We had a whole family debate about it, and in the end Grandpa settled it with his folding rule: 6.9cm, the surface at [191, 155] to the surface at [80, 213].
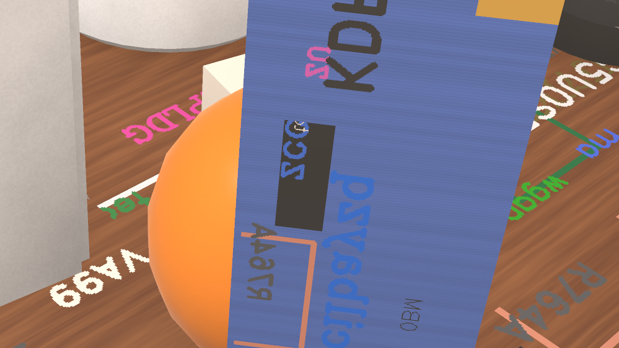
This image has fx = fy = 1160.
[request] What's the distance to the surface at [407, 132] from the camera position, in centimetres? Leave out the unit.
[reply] 18.5
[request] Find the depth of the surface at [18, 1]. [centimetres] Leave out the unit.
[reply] 29.7
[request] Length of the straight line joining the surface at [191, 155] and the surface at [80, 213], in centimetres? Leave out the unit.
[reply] 6.9
